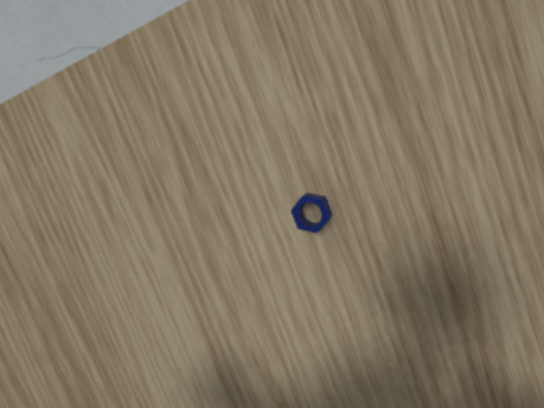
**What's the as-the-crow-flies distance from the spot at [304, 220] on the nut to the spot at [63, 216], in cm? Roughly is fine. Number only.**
11

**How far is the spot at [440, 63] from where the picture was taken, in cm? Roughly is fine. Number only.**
16

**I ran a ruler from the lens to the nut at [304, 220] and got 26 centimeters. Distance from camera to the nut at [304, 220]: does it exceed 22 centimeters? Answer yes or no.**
yes

